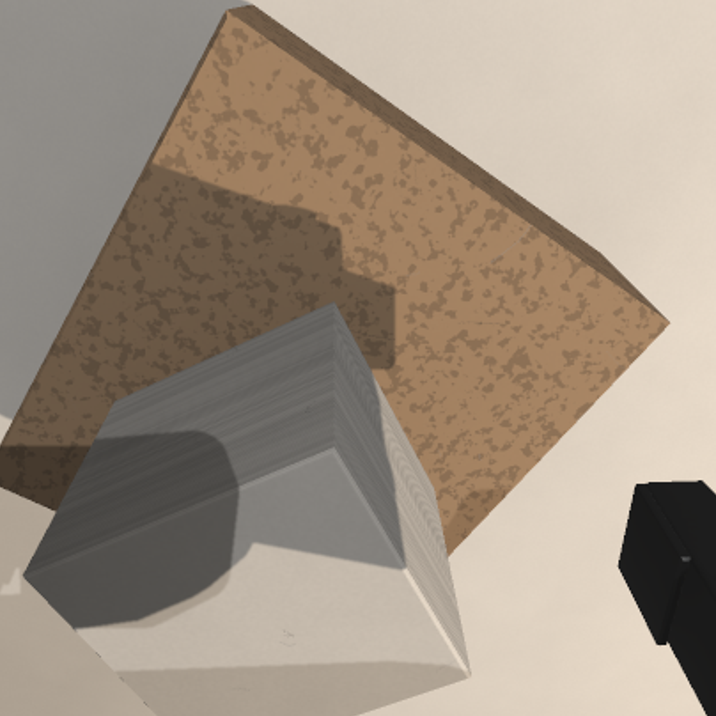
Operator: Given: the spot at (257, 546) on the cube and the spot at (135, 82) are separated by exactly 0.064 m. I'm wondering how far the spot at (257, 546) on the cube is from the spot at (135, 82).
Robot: 0.064 m
